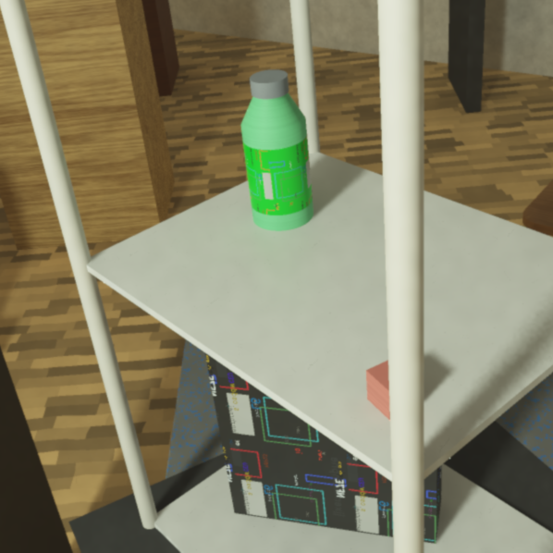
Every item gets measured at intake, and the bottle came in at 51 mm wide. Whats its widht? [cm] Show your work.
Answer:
True size ≈ 5.1 cm (from the question)
No estimate is needed, so the answer is 5.1 cm.
